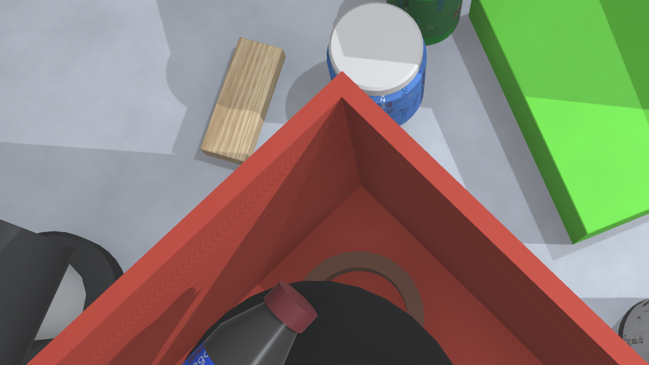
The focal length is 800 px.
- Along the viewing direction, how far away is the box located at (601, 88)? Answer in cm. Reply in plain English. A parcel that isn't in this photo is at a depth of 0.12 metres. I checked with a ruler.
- Estimated at 61.9 centimetres.
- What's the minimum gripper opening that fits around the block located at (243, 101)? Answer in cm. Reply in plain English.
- 4.1 centimetres, roughly.
